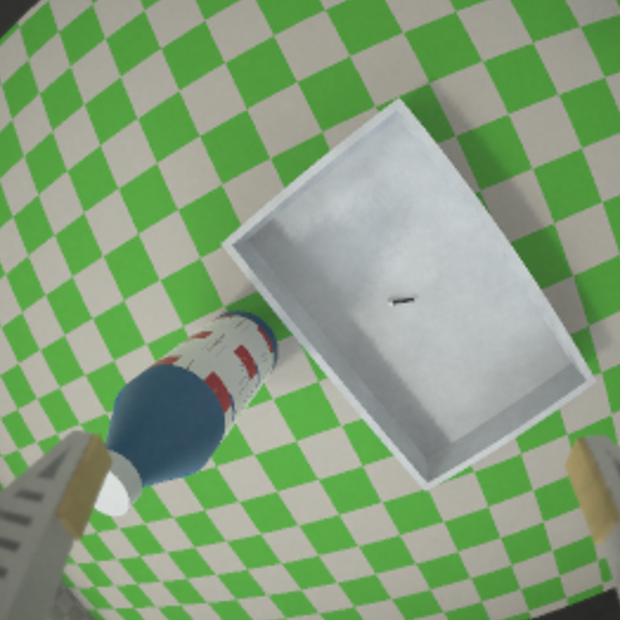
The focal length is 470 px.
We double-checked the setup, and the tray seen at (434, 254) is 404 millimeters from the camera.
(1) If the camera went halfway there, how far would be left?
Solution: That would be 202 millimeters.
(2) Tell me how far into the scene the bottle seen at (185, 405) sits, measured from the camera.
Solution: 287 millimeters from the camera.
